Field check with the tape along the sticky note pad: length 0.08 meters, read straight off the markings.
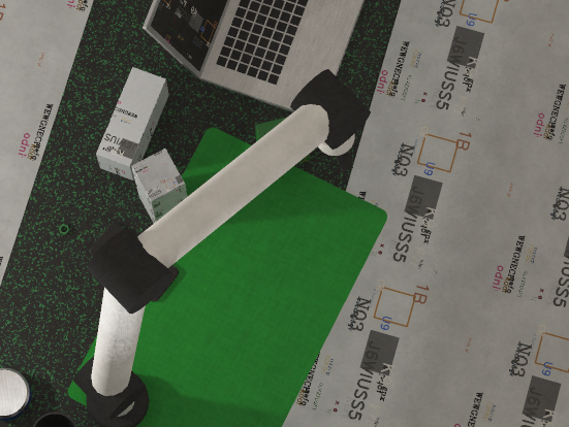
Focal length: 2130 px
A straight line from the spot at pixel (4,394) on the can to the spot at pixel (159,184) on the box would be 0.45 meters long.
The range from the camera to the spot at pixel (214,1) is 3.68 meters.
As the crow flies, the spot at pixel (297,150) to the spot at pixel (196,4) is 0.73 meters.
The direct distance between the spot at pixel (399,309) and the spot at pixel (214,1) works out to 0.91 meters.
